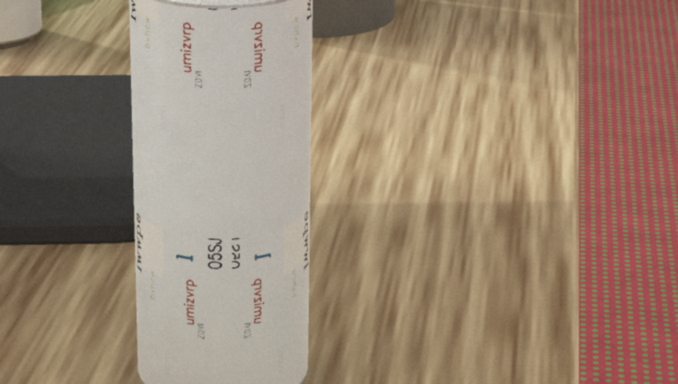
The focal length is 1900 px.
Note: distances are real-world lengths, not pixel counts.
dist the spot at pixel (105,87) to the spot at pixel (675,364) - 67.7 inches.
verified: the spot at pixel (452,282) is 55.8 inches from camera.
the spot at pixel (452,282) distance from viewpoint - 55.8 inches.
